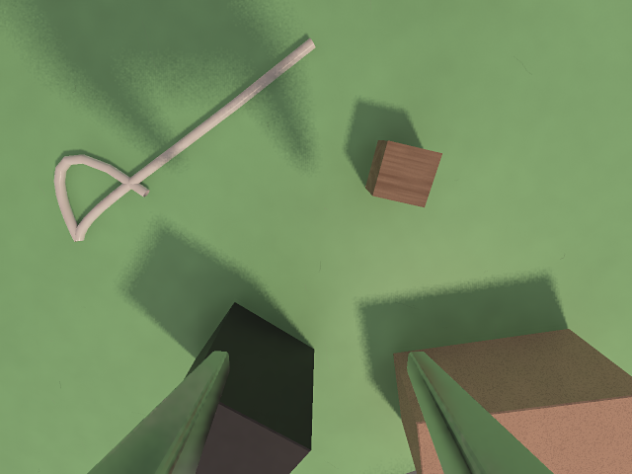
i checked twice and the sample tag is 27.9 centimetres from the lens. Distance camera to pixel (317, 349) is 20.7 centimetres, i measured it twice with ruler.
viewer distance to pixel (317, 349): 20.7 centimetres
